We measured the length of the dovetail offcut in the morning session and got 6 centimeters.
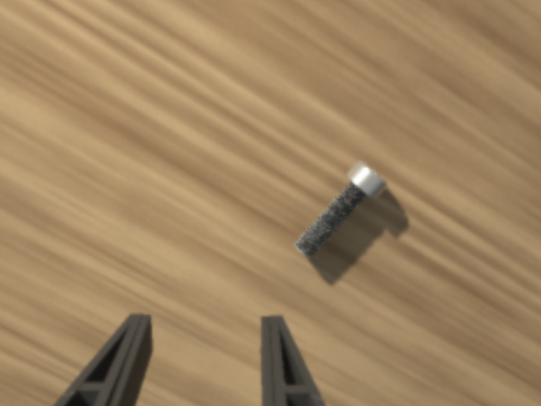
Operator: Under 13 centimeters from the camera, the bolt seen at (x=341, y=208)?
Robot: No.
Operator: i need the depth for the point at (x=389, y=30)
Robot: Approx. 14 centimeters.
